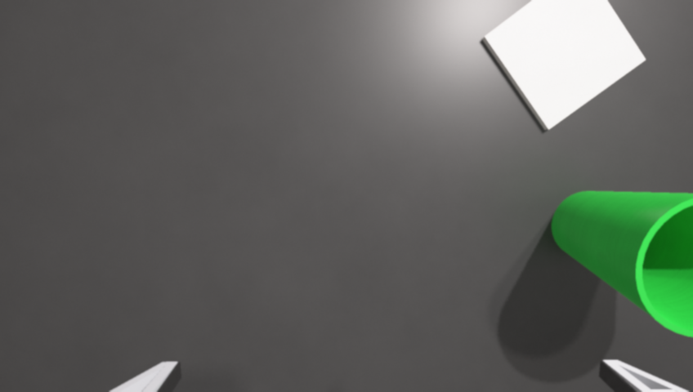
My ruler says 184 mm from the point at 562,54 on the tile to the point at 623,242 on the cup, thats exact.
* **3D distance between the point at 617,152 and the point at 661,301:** 148 mm
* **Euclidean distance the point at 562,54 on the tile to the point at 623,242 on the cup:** 184 mm
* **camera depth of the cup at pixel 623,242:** 275 mm
